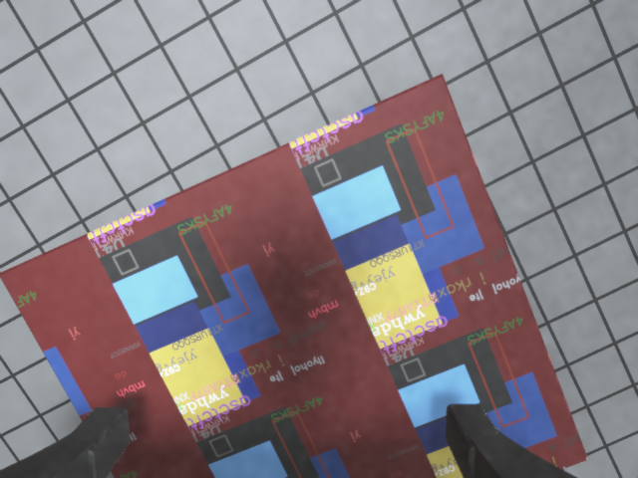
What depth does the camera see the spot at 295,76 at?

16.5 cm

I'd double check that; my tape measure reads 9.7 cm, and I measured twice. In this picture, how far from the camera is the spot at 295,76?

9.7 cm

